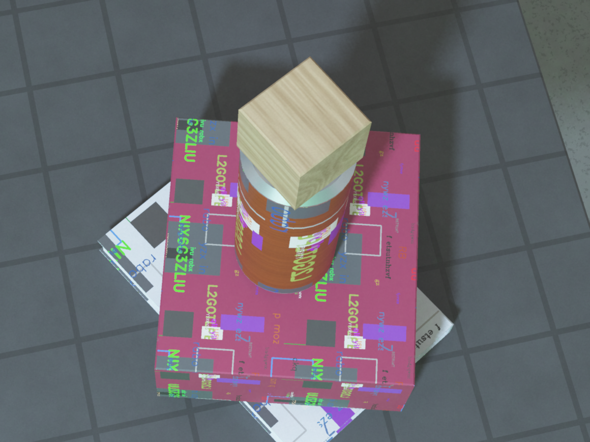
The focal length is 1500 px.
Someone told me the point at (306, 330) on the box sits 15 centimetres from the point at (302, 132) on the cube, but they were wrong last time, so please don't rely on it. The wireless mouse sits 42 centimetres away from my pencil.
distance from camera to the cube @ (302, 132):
63 centimetres.
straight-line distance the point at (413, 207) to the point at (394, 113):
12 centimetres.
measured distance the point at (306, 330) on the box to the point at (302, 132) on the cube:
18 centimetres.
